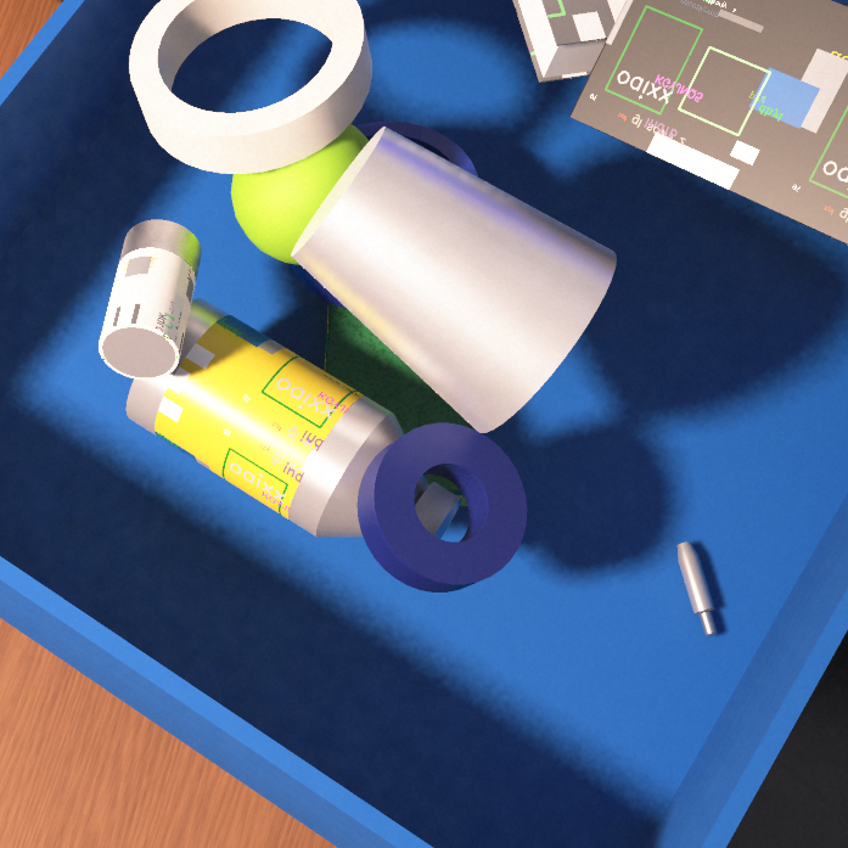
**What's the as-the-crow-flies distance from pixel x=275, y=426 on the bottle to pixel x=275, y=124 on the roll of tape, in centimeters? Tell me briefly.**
Roughly 12.2 cm.

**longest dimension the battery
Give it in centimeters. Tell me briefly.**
6.8 cm.

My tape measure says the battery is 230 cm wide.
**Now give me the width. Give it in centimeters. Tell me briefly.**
It looks closer to 3.2 cm, so I'd double-check that 230 cm.

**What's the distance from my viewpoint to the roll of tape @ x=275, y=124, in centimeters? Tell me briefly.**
The depth is 71.4 cm.

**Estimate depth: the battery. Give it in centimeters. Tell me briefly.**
Maybe 70.3 cm.

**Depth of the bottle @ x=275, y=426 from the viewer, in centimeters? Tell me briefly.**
72 cm.

